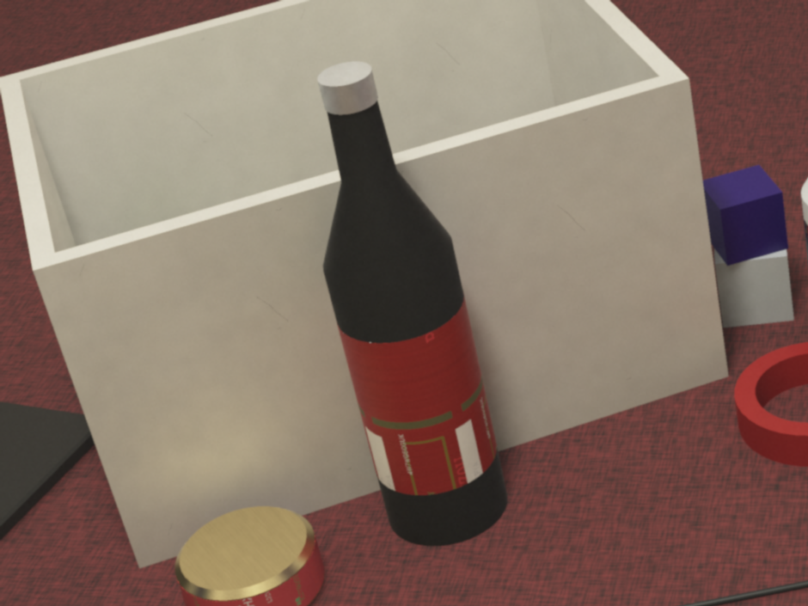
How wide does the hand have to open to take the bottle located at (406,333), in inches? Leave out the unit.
2.9
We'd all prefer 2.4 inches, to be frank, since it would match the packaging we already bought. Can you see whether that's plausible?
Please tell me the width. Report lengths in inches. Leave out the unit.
2.9
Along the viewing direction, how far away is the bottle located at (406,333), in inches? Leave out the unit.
41.8
